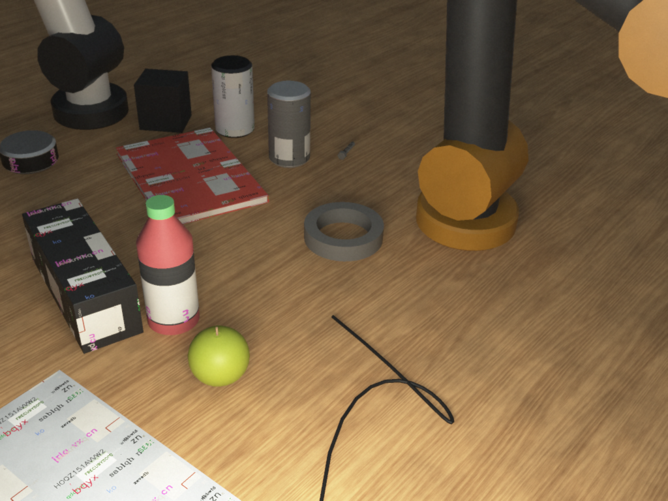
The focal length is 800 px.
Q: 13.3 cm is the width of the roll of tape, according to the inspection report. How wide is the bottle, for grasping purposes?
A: About 7.5 cm.
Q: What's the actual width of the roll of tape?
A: 13.3 cm.
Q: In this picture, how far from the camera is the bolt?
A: About 161.4 cm.
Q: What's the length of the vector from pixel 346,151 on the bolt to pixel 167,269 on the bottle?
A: About 61.1 cm.
